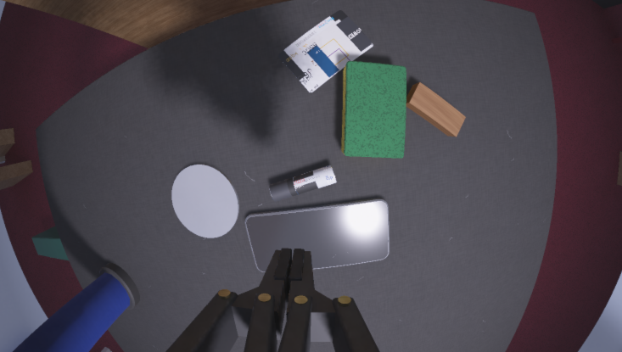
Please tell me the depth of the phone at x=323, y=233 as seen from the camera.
0.247 m.

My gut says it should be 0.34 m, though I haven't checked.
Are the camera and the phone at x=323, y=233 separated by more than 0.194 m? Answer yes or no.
Yes.

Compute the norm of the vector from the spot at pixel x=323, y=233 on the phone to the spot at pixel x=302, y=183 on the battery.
0.062 m.

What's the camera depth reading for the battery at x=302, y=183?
0.226 m.

